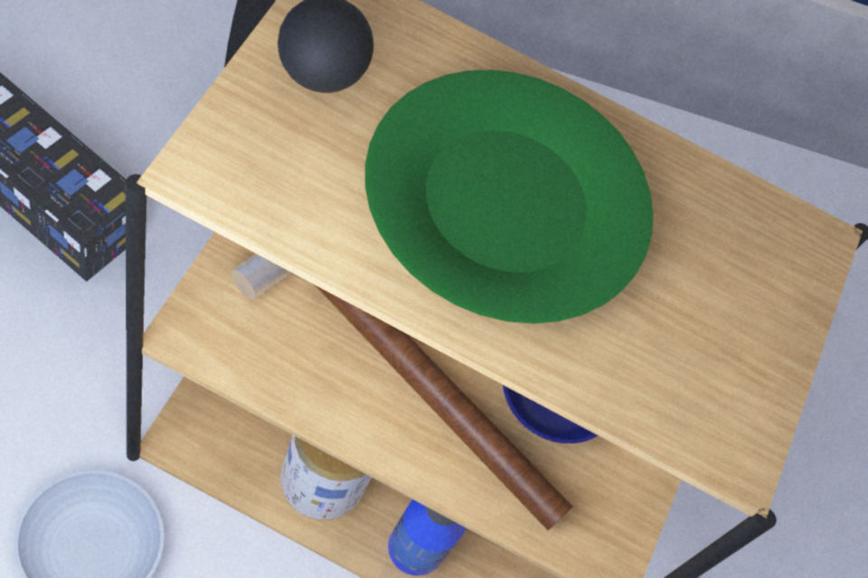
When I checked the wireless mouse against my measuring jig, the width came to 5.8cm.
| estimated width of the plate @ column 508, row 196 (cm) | 17.5 |
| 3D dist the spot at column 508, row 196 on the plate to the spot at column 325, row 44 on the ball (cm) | 13.9 |
